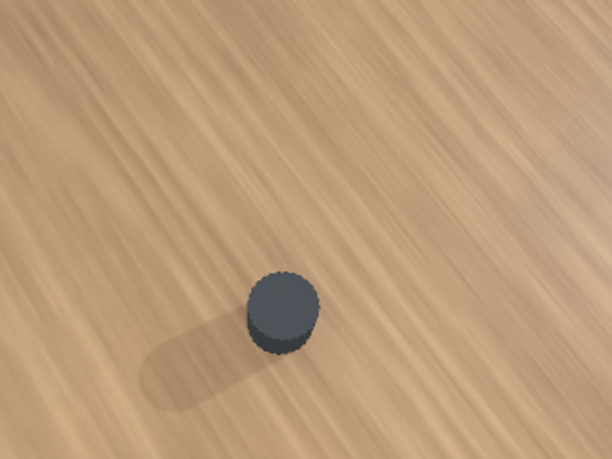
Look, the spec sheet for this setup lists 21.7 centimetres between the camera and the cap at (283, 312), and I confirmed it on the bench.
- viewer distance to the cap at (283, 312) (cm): 21.7
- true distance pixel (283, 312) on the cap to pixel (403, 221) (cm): 8.5
